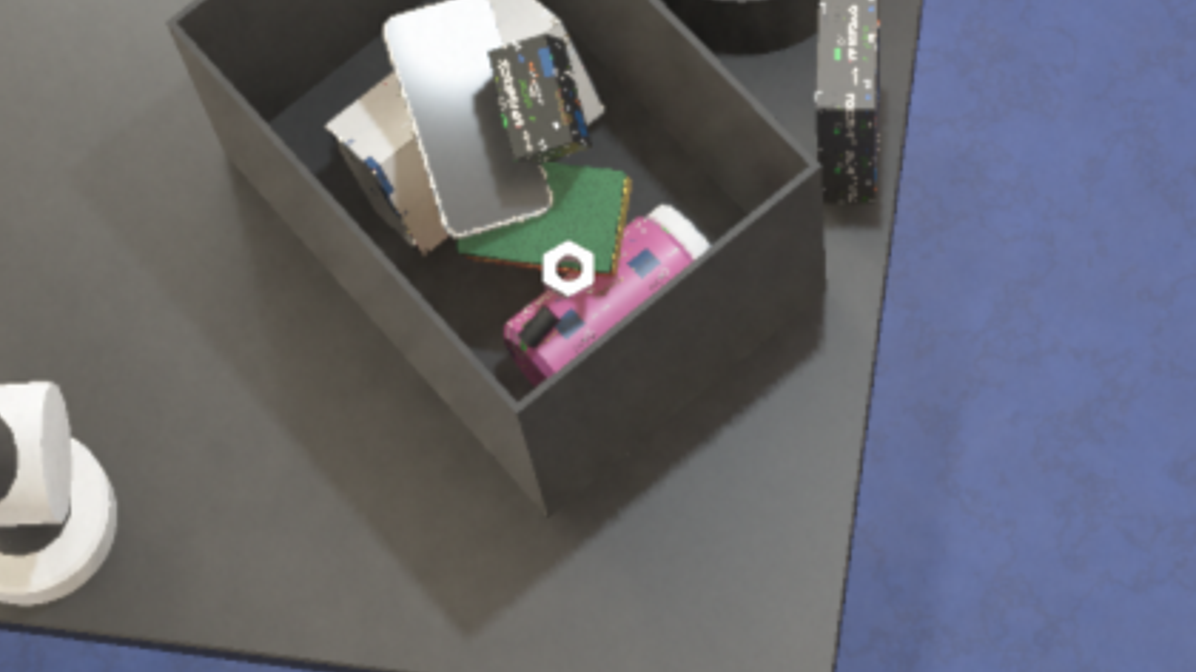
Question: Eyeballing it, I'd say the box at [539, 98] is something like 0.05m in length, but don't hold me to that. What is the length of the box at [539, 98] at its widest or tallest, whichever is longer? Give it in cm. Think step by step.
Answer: Distance: about 228.0 cm
Endpoints: (524, 41), (554, 156)
Size in pixels = sqrt((554 - 524)^2 + (156 - 41)^2) = 119 px
Focal length: about 3410 px
Physical size = distance * size in pixels / focal length = 228.0 * 119 / 3410 = 8.0 cm
